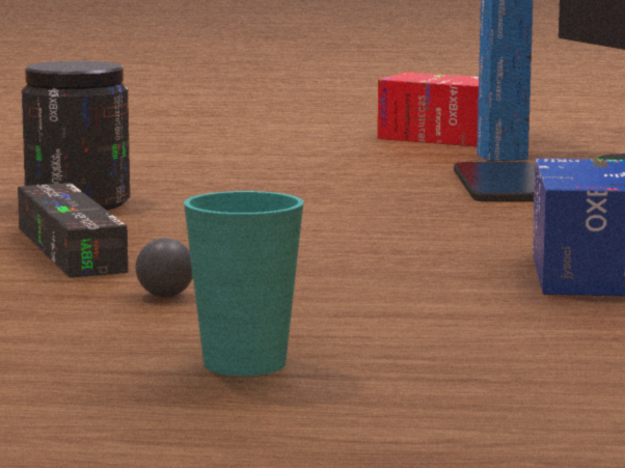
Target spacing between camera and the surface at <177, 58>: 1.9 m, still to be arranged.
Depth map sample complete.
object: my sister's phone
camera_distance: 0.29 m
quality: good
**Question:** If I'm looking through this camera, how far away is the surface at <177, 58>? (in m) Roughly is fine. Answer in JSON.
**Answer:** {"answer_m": 2.58}

